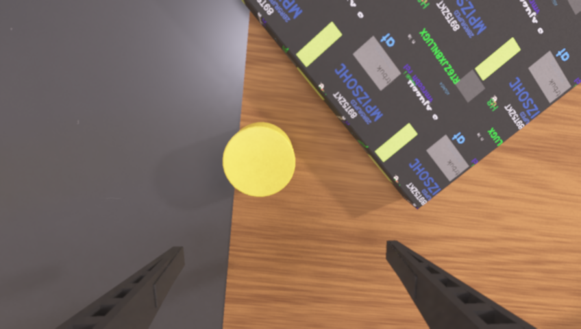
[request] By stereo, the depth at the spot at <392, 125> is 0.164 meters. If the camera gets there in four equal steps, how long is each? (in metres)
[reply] 0.041 m
